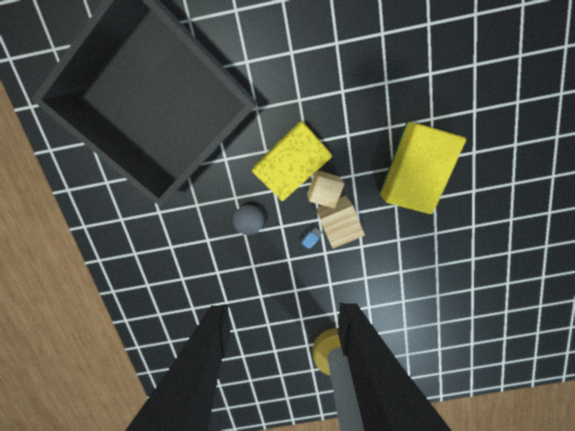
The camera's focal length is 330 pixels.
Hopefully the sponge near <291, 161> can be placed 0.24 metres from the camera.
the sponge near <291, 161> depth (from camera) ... 0.42 metres.
